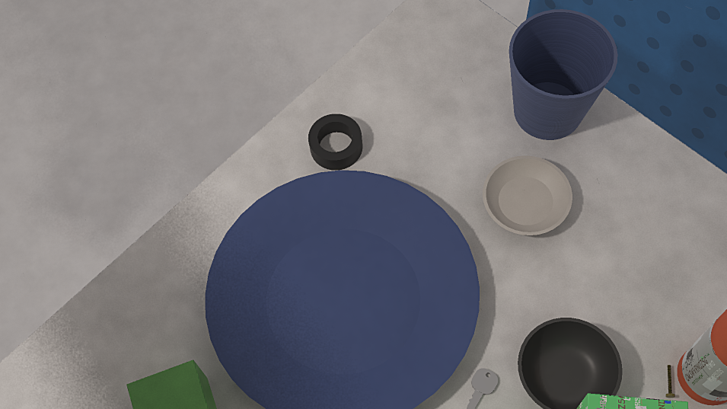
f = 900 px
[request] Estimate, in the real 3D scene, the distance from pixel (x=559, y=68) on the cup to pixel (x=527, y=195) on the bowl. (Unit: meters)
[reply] ~0.128 meters
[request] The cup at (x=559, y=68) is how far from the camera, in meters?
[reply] ~0.841 meters
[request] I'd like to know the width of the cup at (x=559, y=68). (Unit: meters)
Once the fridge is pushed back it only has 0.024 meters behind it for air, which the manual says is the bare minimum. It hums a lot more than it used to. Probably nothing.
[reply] ~0.09 meters
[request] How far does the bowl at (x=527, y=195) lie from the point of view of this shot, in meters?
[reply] ~0.811 meters
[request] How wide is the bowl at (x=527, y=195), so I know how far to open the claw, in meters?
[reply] ~0.078 meters
